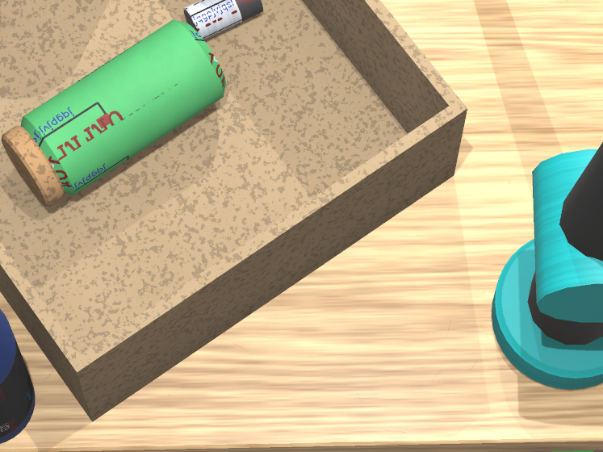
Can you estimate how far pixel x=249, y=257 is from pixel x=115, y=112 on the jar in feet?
about 0.5 ft

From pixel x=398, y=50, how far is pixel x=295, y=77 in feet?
about 0.4 ft

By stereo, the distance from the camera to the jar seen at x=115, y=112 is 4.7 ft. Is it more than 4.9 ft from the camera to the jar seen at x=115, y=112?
no

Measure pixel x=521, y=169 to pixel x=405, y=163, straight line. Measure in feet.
about 0.4 ft

